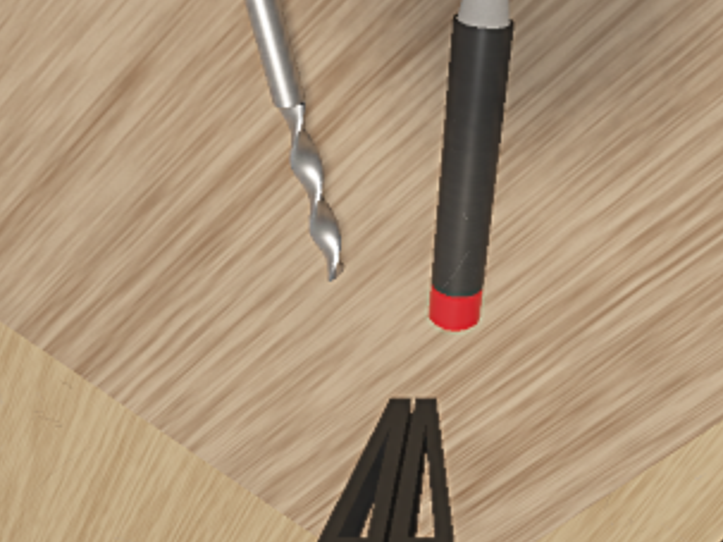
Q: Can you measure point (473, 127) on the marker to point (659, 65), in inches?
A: 2.2 inches
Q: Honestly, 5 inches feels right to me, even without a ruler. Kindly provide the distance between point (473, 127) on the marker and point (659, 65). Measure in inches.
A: ~2.2 inches
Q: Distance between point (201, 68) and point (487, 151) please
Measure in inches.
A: Around 3.4 inches.
